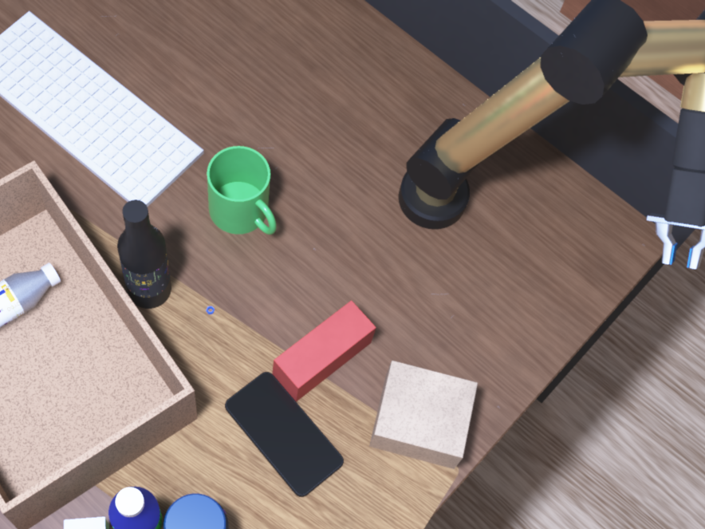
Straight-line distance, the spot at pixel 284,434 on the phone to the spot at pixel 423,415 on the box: 0.18 m.
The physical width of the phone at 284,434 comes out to 0.08 m.
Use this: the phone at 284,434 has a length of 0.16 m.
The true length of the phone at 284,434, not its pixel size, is 0.16 m.
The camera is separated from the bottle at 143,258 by 1.34 m.
